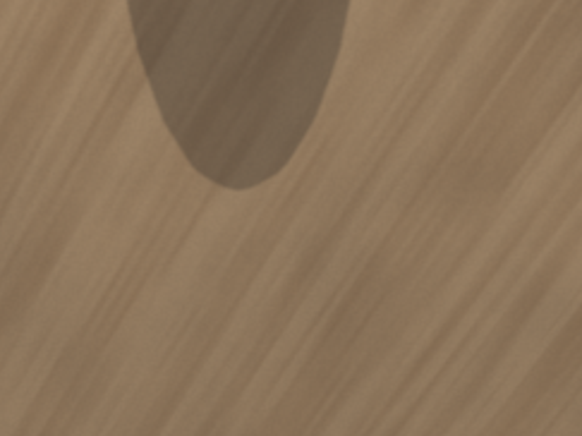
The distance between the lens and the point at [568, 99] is 22.1 cm.
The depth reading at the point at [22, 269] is 22 cm.
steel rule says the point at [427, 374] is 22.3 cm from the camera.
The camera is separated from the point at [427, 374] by 22.3 cm.
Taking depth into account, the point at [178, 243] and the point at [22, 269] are 3 cm apart.
